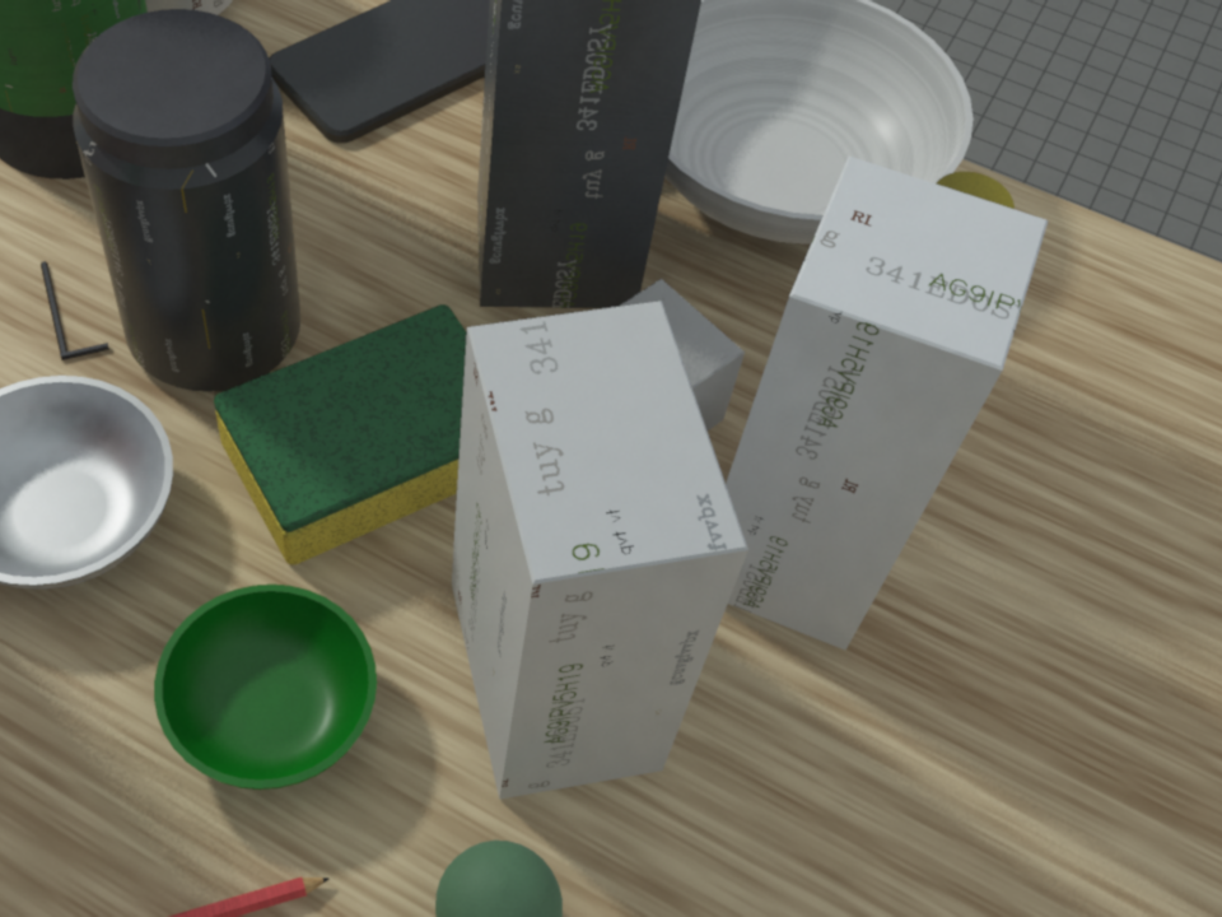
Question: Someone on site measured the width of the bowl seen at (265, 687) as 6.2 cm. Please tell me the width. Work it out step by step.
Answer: Real span = 6.2 cm (from the question)
Answer: 6.2 cm
